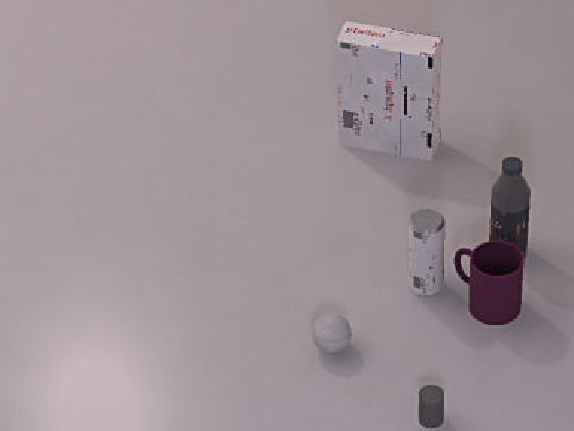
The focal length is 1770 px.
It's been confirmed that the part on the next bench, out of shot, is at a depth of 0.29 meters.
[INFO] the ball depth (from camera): 2.5 meters
